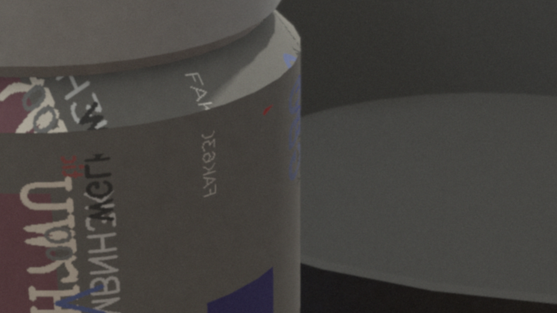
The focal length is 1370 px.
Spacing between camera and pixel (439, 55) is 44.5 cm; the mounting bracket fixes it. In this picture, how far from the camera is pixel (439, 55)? 44.5 cm
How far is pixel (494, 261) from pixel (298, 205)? About 15.8 cm
